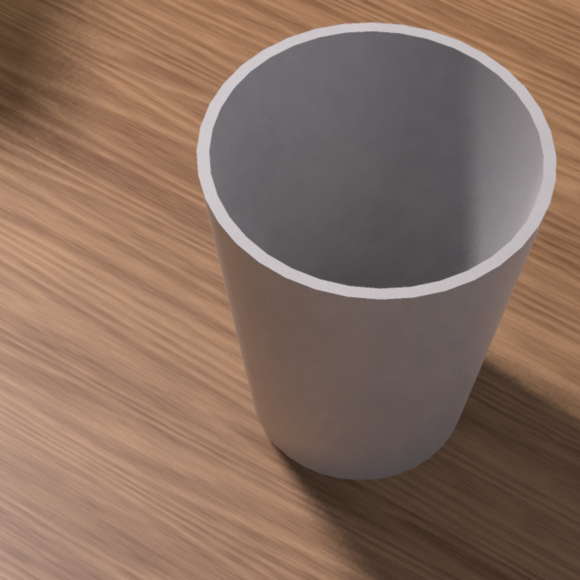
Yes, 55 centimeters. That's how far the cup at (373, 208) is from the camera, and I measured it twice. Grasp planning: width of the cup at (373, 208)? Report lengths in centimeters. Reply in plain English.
The physical width of the cup at (373, 208) comes out to 8.8 centimeters.

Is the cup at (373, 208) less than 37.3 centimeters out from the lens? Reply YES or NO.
NO.

